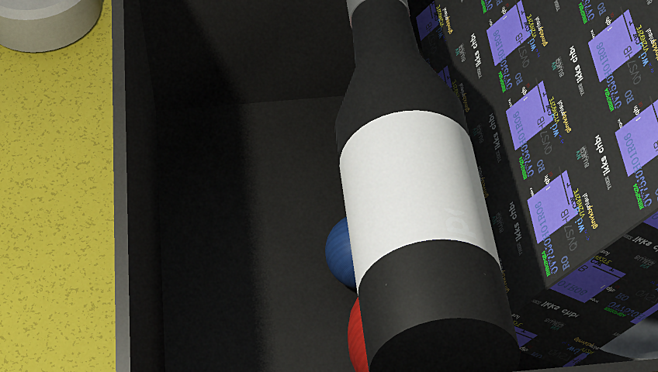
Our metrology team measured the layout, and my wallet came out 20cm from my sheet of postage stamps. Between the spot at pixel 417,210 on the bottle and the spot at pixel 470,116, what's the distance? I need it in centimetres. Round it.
12cm.
